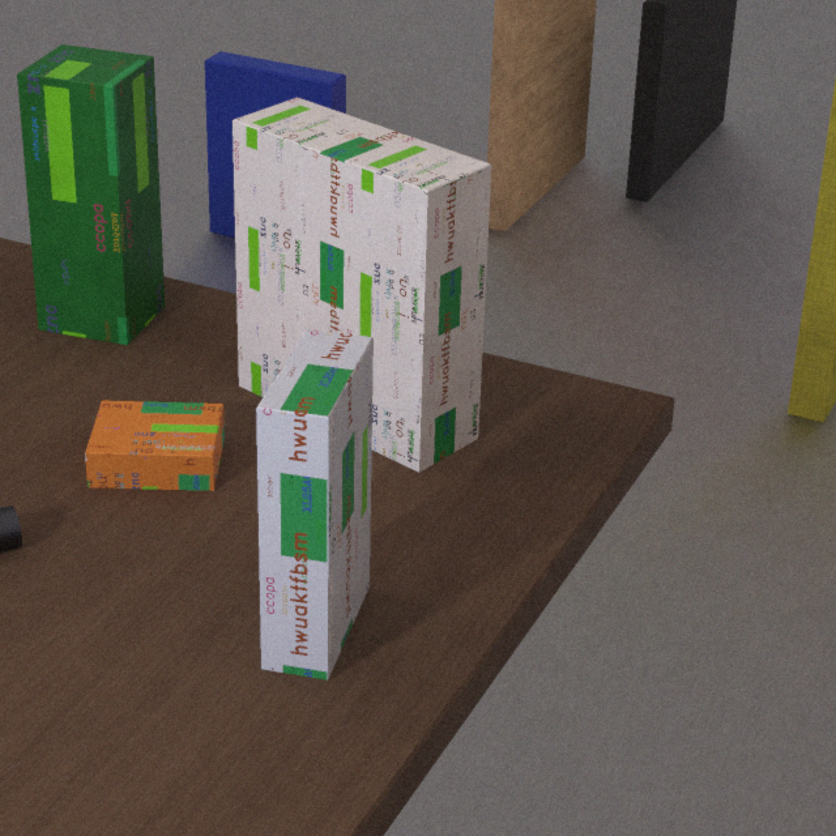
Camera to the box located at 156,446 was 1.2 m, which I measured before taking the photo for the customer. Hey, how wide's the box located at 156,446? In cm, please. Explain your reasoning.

Distance from the camera = 120.0 cm (your figure)
Edges: (89, 444), (221, 447)
Apparent size = √((221 − 89)² + (447 − 444)²) = 132 px
Focal length ≈ 1860 px
True size = distance from the camera × apparent size / focal length = 120.0 × 132 / 1860 = 8.5 cm
